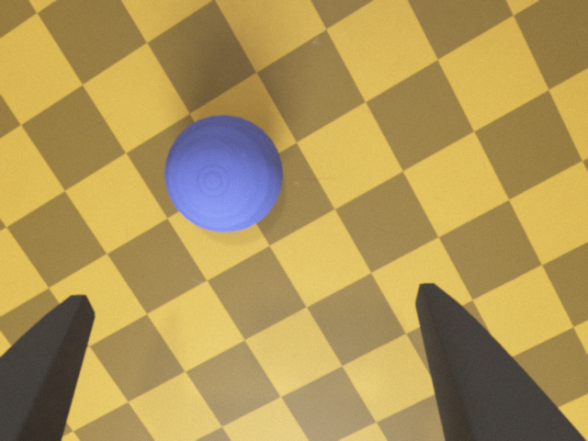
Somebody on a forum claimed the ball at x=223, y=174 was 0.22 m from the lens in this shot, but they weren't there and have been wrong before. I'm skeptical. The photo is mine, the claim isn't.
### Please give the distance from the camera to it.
0.16 m

